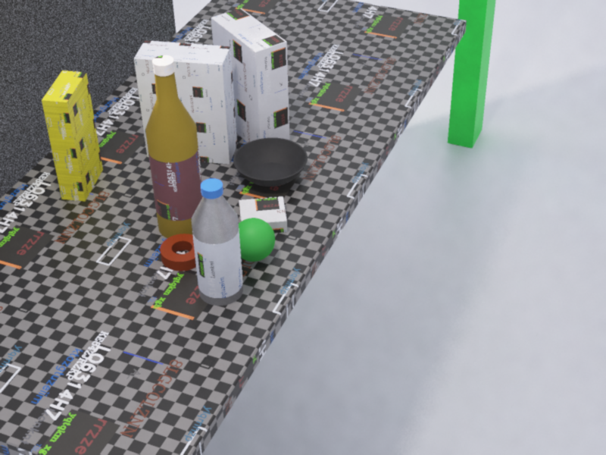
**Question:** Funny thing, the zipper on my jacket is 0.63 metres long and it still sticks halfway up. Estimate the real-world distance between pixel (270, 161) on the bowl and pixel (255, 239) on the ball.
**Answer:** 0.28 metres

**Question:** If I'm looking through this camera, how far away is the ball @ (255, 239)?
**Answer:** 1.55 metres

